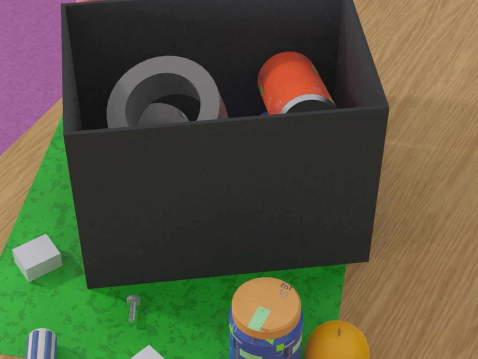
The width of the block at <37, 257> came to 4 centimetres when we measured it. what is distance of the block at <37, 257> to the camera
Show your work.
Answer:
Real size ≈ 4.0 cm (your figure)
Edges: (18, 266), (56, 248)
Size in the image = √((56 - 18)² + (266 - 248)²) = 42 px
Focal length ≈ 1070 px
Distance = focal length × real size / size in the image = 1070 × 4.0 / 42 = 101.9 cm
